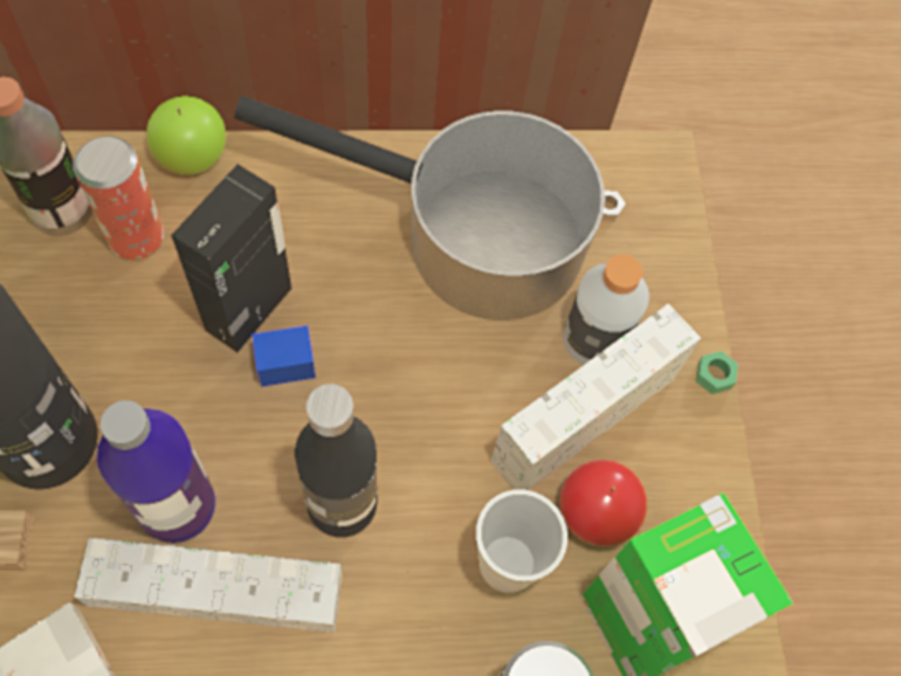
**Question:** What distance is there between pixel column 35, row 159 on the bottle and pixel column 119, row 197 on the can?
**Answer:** ~79 millimeters

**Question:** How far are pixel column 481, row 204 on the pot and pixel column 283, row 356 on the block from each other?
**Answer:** ~255 millimeters

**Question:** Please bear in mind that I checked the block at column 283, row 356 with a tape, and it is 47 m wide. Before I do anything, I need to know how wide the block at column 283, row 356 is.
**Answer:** I think there's been a mix-up: it looks like 47 millimeters, not 47 m.

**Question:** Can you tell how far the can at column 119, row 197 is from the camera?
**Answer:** ~888 millimeters

